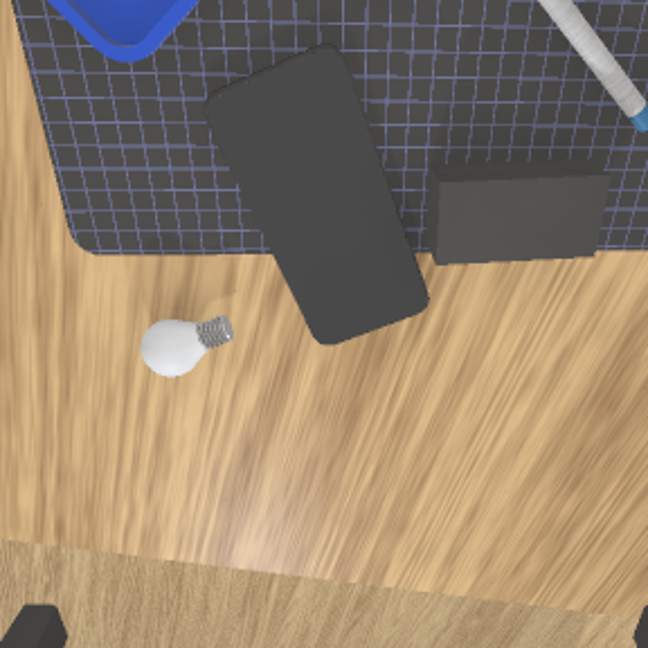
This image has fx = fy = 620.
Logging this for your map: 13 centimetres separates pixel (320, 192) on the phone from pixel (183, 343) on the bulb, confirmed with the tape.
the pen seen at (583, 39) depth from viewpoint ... 34.4 centimetres
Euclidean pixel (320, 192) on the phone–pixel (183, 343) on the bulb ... 13 centimetres
